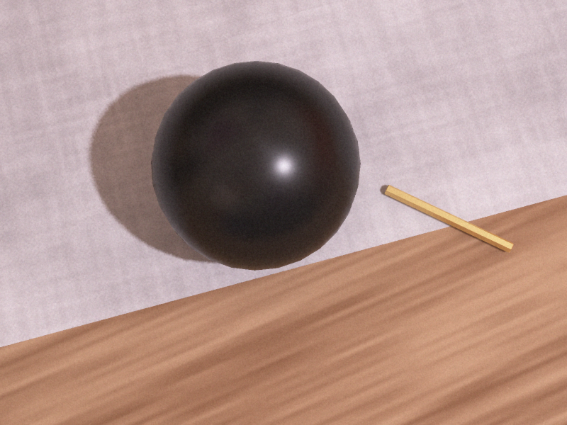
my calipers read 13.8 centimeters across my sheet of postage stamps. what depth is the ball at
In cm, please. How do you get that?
True size ≈ 6.4 cm
Opposite edges: (166, 218), (345, 112)
Size in the image = √((345 - 166)² + (218 - 112)²) = 208 px
Focal length ≈ 850 px
Distance = focal length · true size / size in the image = 850 · 6.4 / 208 = 26.2 cm
